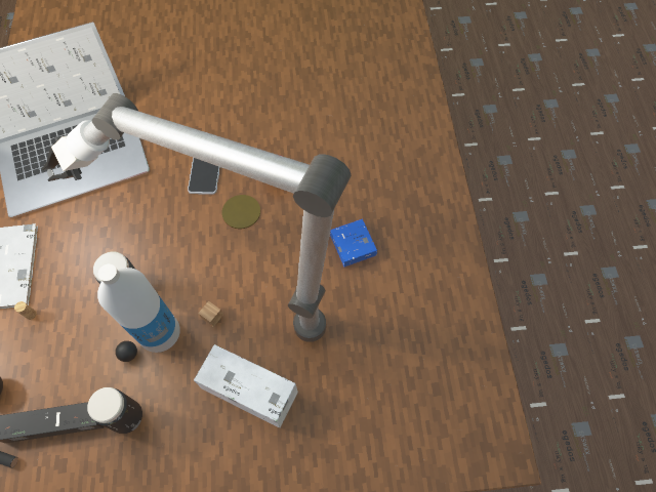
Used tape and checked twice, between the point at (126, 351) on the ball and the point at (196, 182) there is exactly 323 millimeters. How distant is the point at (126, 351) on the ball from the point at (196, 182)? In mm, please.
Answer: It comes to 323 millimeters.
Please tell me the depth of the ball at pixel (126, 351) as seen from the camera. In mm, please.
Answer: 872 millimeters from the camera.
